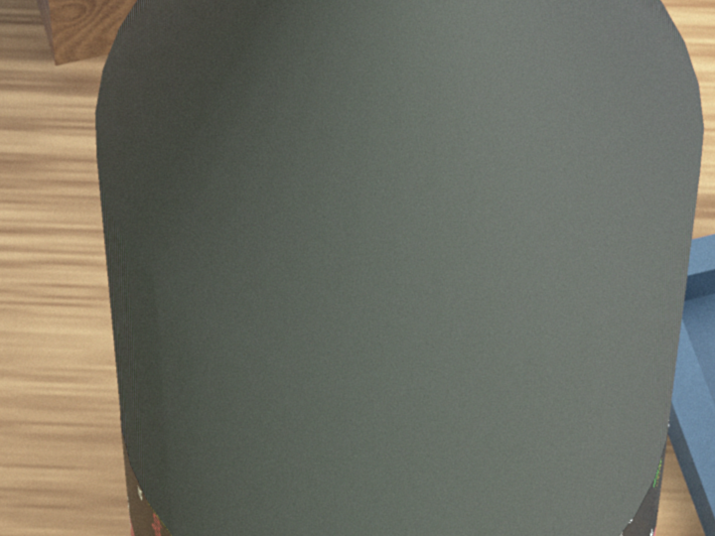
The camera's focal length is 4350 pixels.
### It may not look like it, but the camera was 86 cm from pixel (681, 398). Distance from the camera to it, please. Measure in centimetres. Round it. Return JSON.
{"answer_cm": 86}

